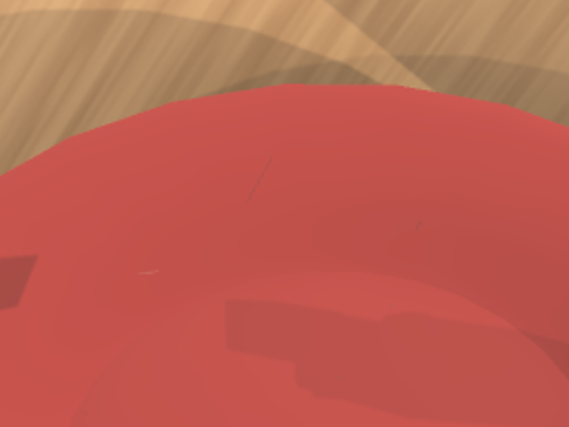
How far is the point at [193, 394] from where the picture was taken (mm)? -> about 201 mm
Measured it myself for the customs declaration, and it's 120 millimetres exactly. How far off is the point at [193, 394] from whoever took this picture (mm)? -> 120 mm
